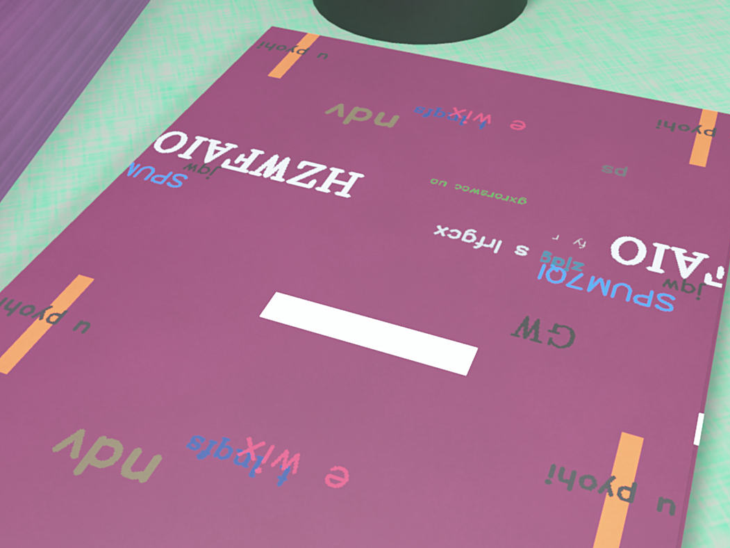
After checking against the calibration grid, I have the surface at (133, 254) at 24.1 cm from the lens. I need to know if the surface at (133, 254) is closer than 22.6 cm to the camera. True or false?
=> false
